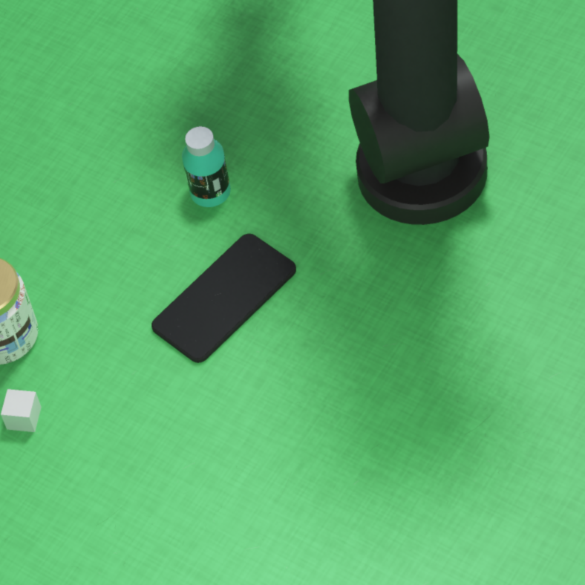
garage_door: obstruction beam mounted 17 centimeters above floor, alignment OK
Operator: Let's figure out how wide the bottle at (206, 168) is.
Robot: 4 centimeters
